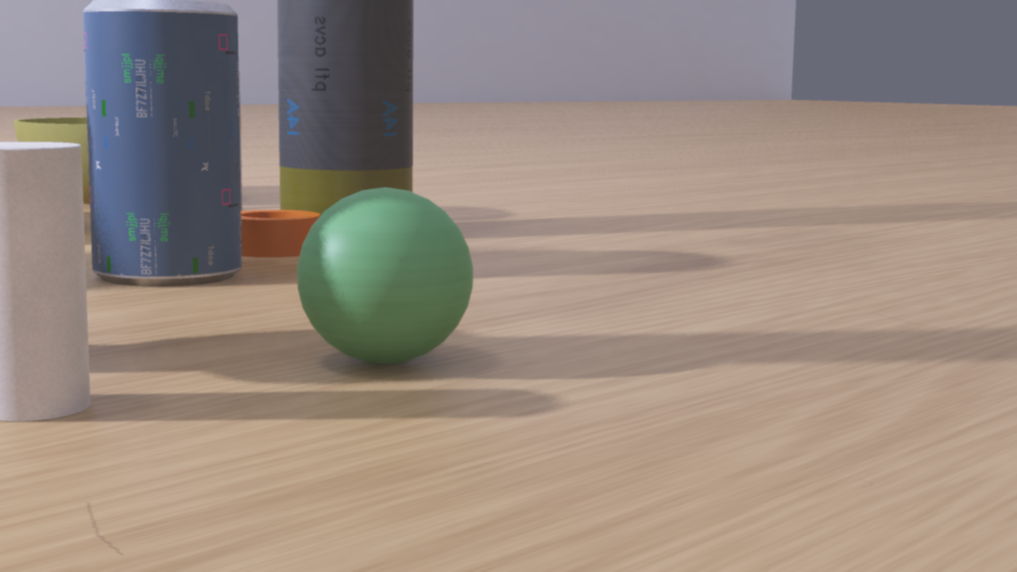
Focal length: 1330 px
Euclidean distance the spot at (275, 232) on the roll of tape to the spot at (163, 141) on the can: 0.115 m
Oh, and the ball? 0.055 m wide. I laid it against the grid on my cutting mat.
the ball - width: 0.055 m
